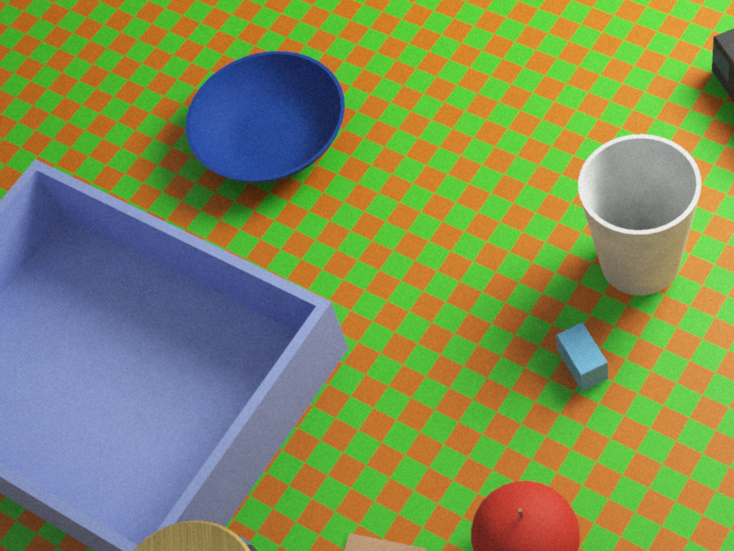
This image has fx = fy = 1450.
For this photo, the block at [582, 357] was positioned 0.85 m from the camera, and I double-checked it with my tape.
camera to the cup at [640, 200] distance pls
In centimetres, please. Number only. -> 88.9
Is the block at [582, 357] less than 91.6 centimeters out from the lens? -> Yes.
